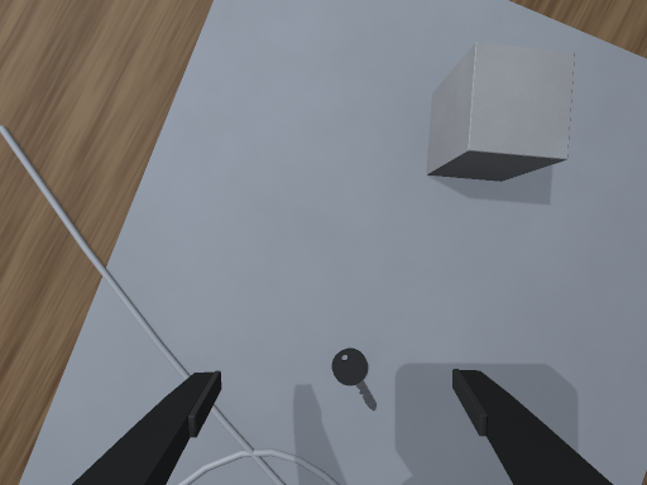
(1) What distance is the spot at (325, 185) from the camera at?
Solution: approximately 0.259 m
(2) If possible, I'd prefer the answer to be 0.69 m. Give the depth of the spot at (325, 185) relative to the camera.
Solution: approximately 0.259 m
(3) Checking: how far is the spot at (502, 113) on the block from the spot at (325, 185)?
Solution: approximately 0.106 m
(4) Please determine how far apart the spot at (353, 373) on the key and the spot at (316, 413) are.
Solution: approximately 0.034 m
